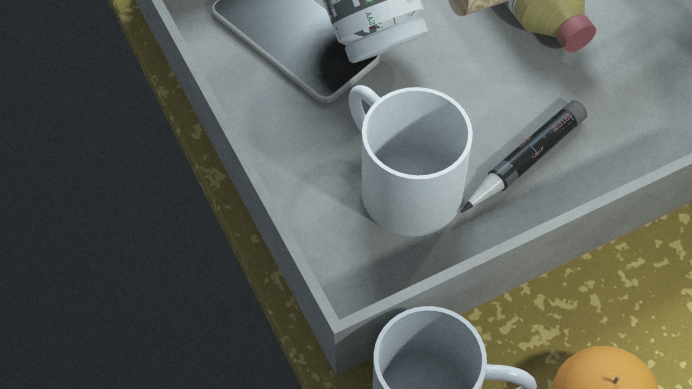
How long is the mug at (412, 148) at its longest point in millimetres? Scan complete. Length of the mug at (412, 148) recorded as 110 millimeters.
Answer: 110 millimeters.
